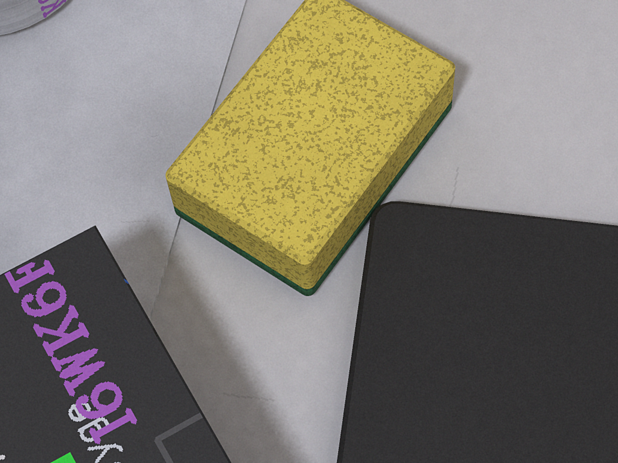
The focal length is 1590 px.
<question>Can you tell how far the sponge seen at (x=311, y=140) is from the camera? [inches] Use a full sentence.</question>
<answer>The sponge seen at (x=311, y=140) has a depth from the camera of 22.9 inches.</answer>
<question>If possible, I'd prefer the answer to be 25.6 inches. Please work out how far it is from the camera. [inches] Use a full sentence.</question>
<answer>The sponge seen at (x=311, y=140) has a depth from the camera of 22.9 inches.</answer>
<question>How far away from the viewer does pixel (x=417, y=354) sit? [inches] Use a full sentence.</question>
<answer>Along the camera's viewing axis, pixel (x=417, y=354) is 22.5 inches out.</answer>
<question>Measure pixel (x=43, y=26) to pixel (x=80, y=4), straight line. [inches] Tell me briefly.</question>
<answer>Straight-line distance, pixel (x=43, y=26) to pixel (x=80, y=4): 0.7 inches.</answer>
